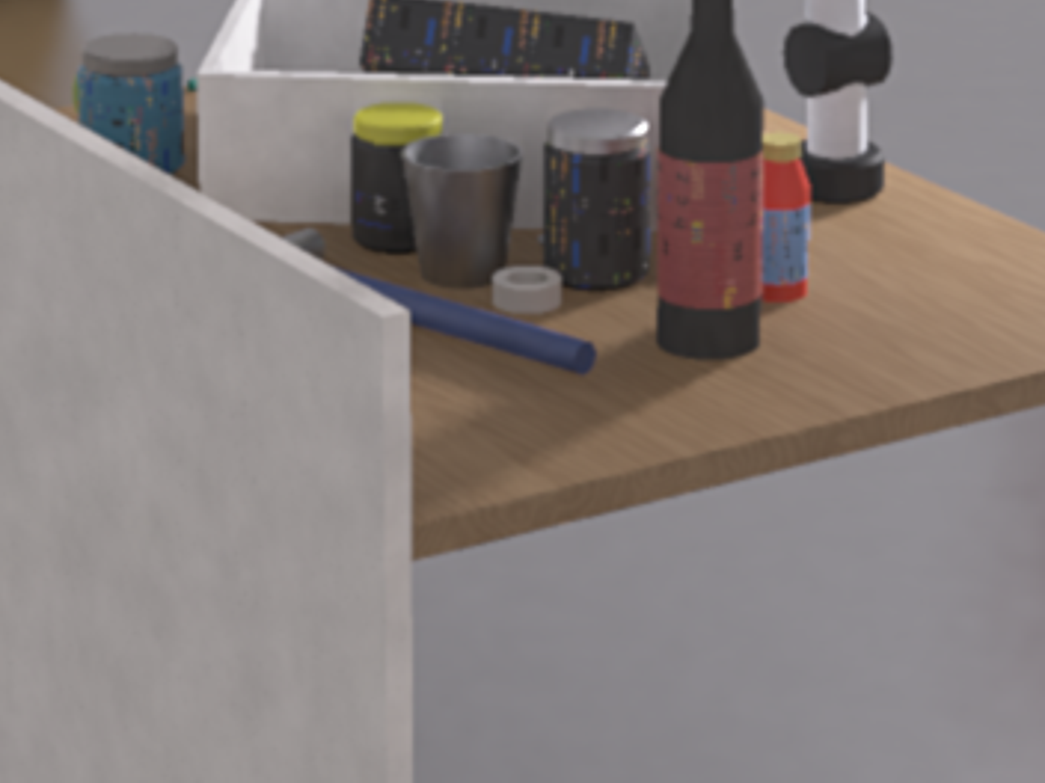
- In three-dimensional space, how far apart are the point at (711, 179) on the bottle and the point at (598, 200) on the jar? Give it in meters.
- It's about 0.17 m.
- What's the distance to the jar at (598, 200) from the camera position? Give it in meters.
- I'd estimate 3.4 m.
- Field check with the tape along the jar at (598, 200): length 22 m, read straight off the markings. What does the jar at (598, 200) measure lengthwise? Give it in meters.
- About 0.13 m, going by the photo. Is 22 m a typo?
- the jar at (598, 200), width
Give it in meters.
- 0.08 m wide.
